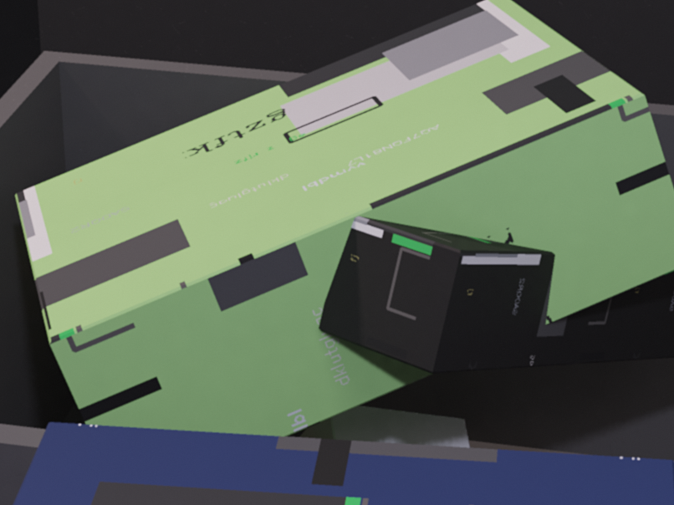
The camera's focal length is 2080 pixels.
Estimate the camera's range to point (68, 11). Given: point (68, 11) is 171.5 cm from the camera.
That's given as 171.5 cm.

